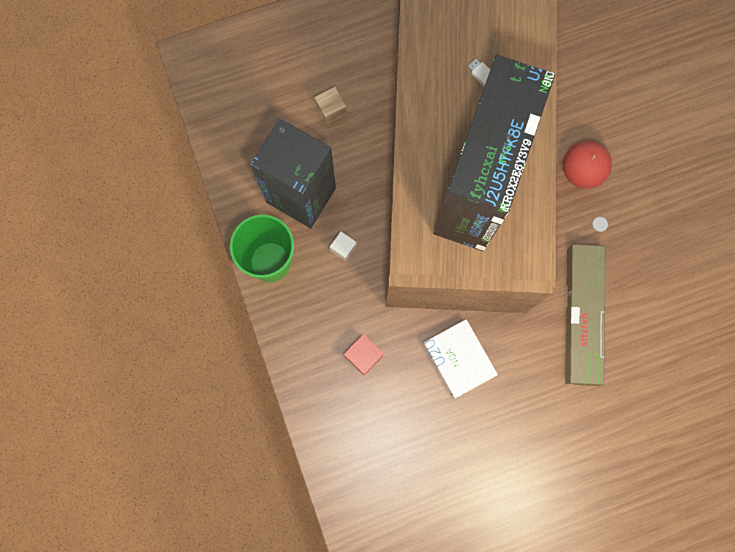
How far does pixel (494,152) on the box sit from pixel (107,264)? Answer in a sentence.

That's roughly 57.2in.

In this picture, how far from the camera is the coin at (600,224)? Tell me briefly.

Estimated at 52.5in.

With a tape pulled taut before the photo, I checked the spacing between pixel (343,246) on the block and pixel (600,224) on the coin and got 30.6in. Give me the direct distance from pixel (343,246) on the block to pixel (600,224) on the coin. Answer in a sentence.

The stated value is 30.6in.

